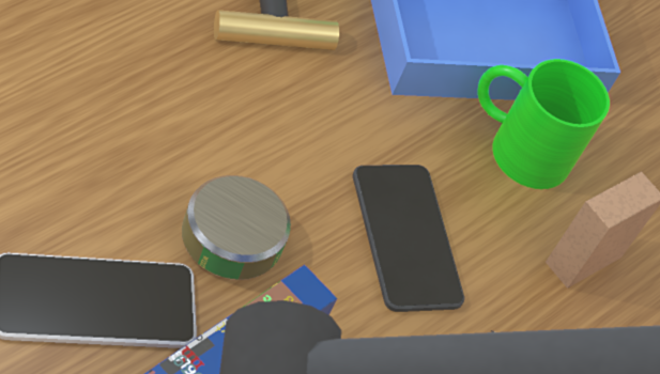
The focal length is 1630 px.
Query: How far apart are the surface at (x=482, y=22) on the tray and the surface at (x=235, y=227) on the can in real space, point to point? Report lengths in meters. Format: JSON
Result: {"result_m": 0.39}
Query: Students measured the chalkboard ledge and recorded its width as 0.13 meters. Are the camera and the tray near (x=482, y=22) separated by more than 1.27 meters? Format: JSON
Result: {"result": true}
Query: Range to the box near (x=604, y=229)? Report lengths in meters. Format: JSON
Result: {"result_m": 1.33}
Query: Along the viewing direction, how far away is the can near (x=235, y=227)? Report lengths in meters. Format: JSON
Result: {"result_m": 1.31}
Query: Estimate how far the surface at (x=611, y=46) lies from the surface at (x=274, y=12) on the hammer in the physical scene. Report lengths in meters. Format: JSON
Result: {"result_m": 0.32}
